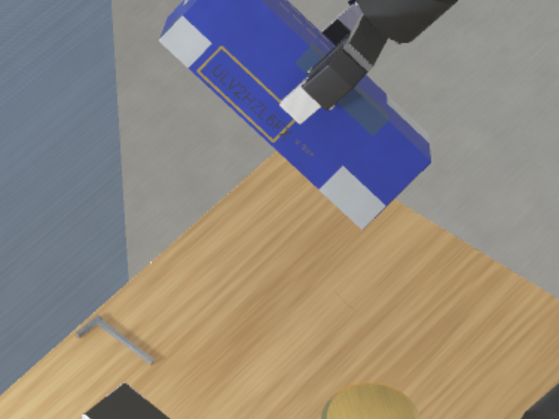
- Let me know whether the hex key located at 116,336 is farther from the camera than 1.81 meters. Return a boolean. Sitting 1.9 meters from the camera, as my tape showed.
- true
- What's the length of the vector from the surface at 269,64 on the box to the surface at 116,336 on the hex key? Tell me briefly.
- 0.29 meters
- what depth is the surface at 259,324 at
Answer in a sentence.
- That's 1.92 meters.
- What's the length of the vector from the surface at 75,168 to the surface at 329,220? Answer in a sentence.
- It comes to 0.34 meters.
